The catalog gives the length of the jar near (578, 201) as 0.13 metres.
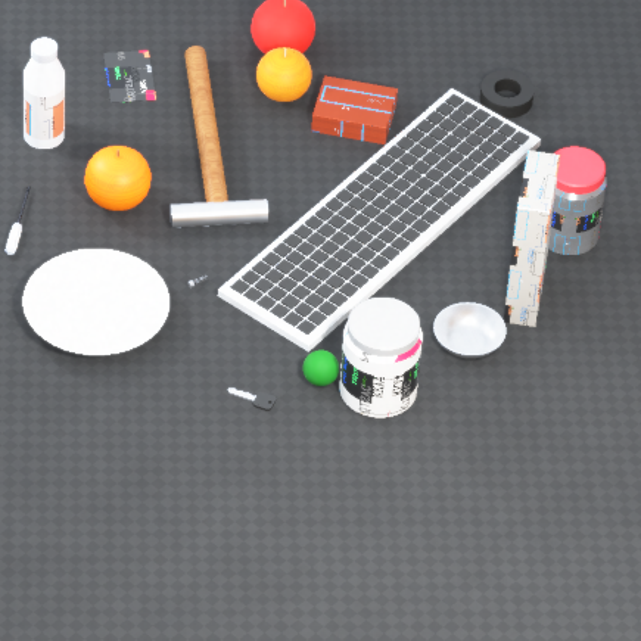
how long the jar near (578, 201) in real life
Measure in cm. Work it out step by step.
True size ≈ 13.0 cm (your figure)
So the length is 13.0 cm.
